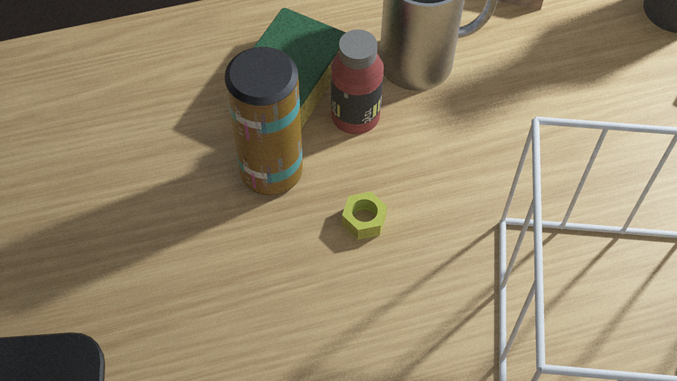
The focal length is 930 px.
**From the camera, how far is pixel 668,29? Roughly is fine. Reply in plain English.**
Depth: 86 cm.

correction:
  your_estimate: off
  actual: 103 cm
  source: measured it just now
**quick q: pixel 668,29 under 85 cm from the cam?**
No.

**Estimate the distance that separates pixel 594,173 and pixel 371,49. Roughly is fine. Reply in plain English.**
26 cm

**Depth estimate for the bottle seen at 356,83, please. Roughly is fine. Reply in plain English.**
The depth is 89 cm.

